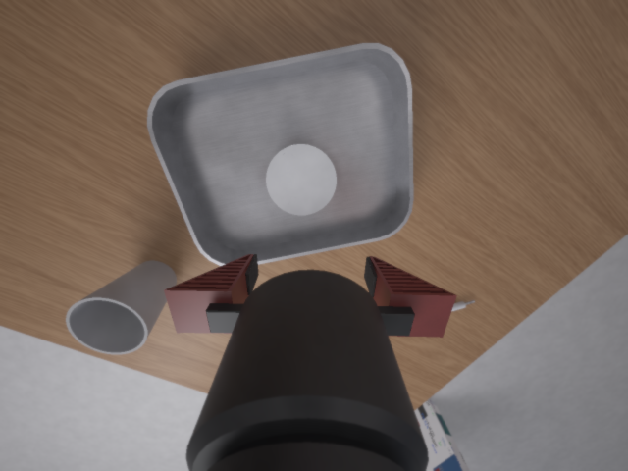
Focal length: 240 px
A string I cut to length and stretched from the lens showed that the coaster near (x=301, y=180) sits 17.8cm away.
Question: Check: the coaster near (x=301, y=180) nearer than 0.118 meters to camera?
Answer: no

